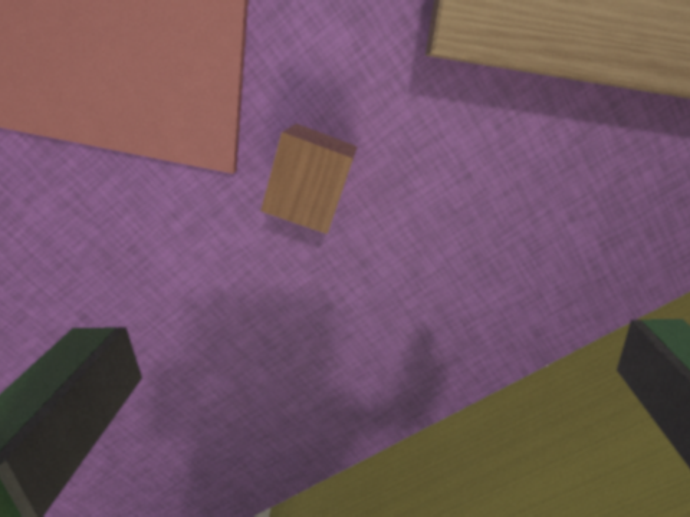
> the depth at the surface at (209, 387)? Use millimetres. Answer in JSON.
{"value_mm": 246}
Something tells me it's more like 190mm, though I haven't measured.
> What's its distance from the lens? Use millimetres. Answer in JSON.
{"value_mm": 246}
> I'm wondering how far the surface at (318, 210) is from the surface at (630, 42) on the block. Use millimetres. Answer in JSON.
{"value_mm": 124}
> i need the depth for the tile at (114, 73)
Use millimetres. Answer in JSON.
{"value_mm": 179}
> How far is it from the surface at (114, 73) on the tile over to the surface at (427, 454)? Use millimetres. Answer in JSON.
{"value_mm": 421}
